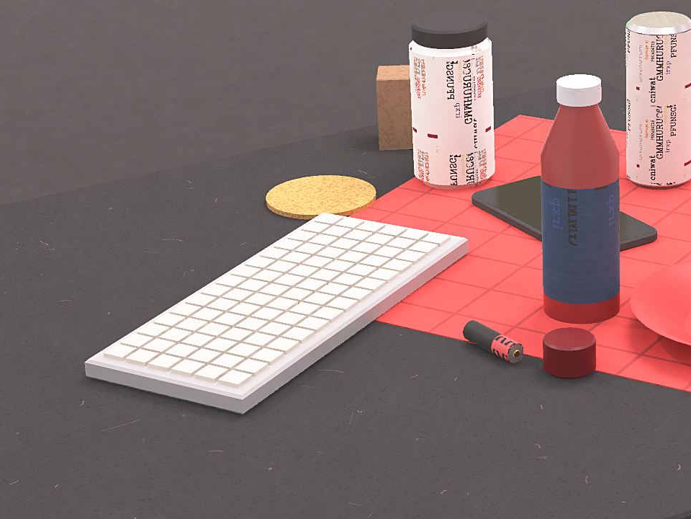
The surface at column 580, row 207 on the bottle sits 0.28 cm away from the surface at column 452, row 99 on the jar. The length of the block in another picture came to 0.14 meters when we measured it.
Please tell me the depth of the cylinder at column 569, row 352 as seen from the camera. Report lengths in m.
1.45 meters
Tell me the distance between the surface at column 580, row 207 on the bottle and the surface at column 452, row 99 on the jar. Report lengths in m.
About 0.28 meters, going by the photo. Is 0.28 cm a typo?
